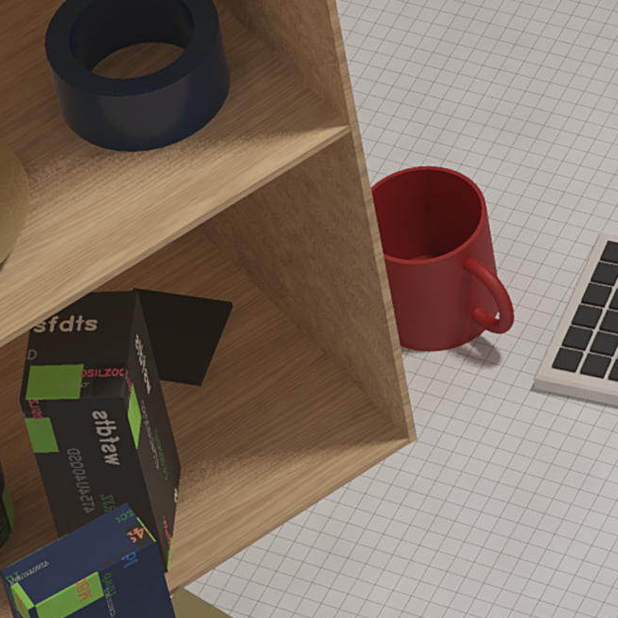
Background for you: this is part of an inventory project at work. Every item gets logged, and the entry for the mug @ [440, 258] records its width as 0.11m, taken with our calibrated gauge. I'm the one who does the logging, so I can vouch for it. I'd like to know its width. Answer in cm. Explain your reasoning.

Physical size ≈ 11.0 cm, as given
Answer: 11.0 cm
